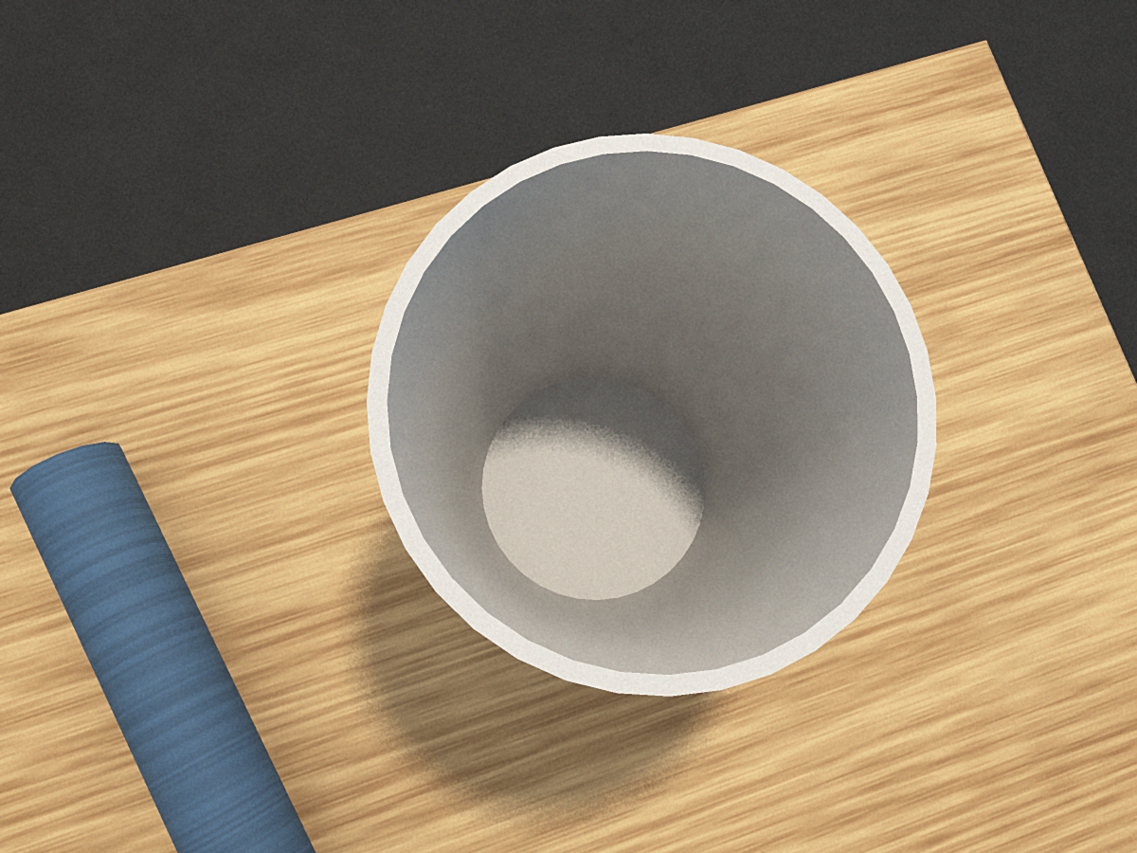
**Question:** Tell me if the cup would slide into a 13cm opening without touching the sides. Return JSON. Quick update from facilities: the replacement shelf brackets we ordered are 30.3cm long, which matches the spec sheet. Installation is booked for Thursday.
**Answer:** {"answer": true}

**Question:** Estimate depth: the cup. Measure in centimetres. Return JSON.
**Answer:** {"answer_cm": 25.6}

